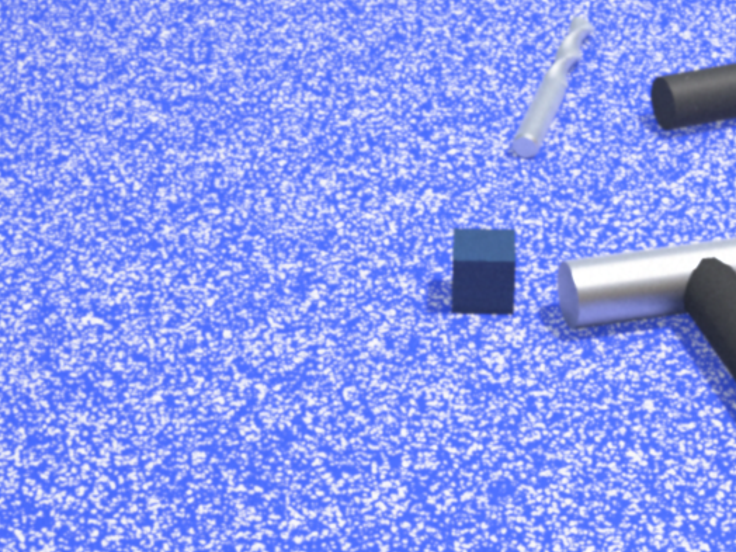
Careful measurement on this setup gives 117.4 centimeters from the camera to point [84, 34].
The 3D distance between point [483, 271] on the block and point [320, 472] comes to 12.3 centimeters.
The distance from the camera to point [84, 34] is 117.4 centimeters.
